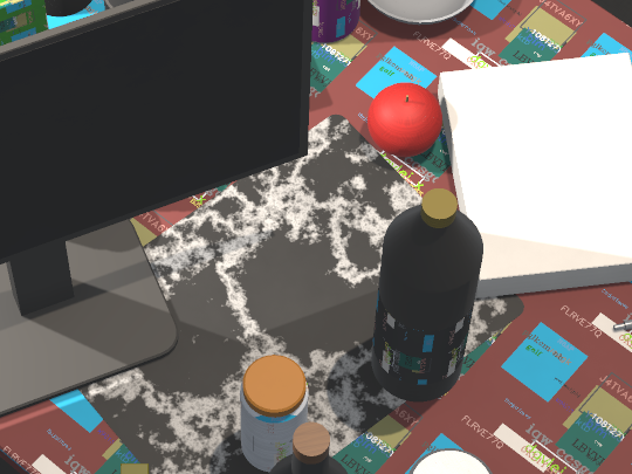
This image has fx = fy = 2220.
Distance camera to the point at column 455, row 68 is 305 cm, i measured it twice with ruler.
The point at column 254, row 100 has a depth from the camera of 259 cm.
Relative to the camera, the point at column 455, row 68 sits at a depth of 305 cm.
